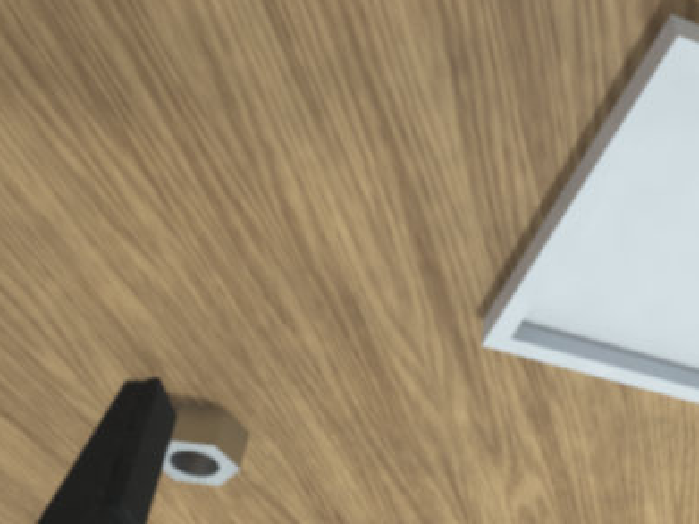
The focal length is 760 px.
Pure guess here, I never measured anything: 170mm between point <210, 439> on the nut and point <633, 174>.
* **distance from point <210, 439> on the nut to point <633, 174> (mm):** 196
